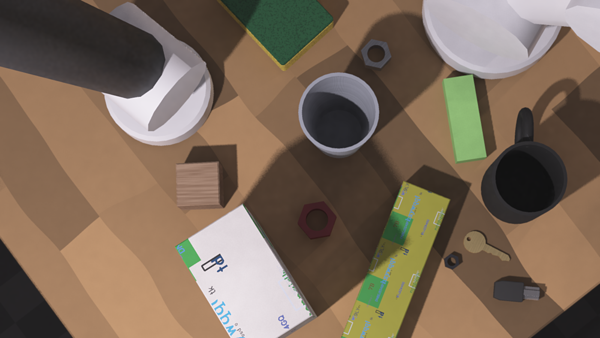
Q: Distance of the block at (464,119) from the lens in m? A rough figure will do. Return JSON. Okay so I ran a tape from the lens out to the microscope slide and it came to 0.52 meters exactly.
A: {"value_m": 1.14}
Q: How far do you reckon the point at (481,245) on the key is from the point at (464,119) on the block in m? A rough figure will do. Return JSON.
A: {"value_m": 0.12}
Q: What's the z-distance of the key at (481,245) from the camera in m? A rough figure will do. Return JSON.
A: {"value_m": 1.14}
